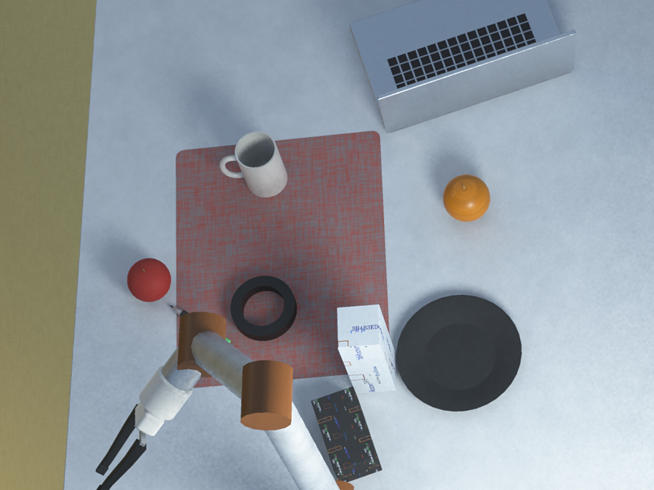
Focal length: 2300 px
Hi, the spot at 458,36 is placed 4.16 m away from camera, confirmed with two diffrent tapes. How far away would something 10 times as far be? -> 41.6 m
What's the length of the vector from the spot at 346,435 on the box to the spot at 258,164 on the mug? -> around 0.58 m
